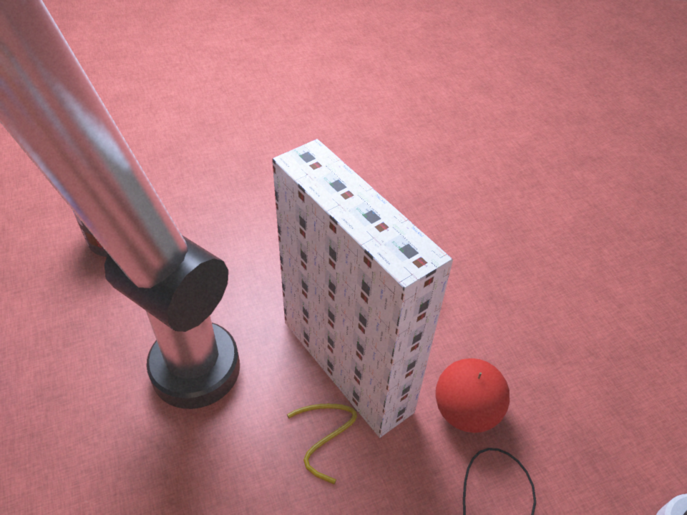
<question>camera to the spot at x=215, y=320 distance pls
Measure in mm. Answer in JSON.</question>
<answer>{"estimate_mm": 811}</answer>
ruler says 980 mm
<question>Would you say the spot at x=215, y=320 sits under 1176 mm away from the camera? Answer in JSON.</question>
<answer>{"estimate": true}</answer>
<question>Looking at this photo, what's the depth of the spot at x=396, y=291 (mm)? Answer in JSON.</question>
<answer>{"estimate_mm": 617}</answer>
